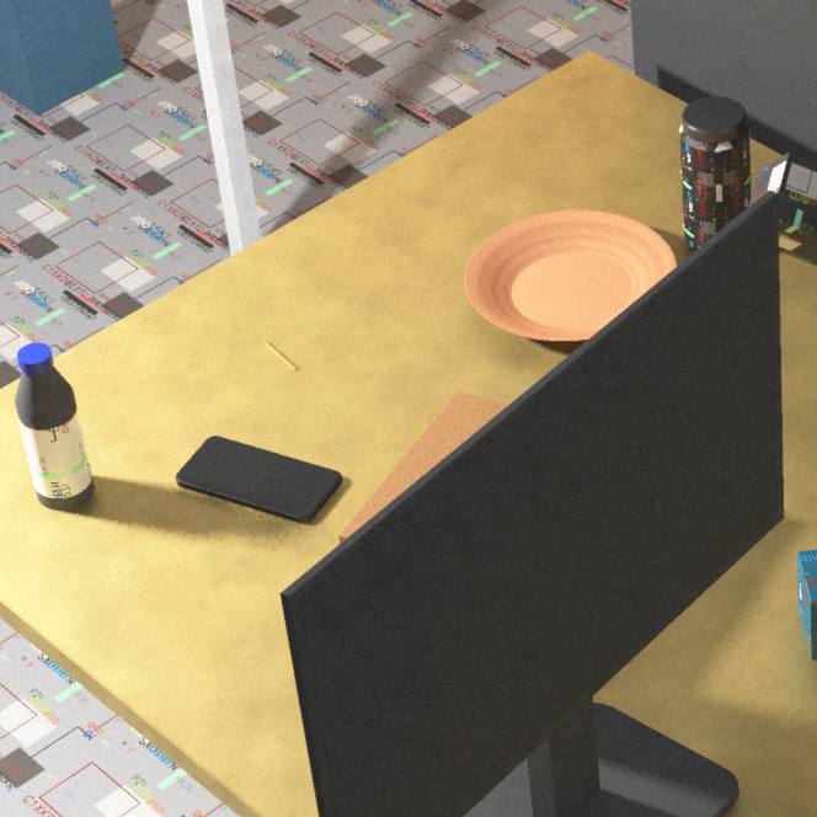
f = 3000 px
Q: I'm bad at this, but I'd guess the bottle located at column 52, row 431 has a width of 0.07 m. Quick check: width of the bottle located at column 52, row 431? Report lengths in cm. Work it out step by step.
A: Distance ≈ 267.5 cm
Opposite edges: (23, 432), (79, 419)
Size in pixels = √((79 - 23)² + (432 - 419)²) = 57 px
Actual size = distance × size in pixels / focal length = 267.5 × 57 / 3000 = 5.1 cm
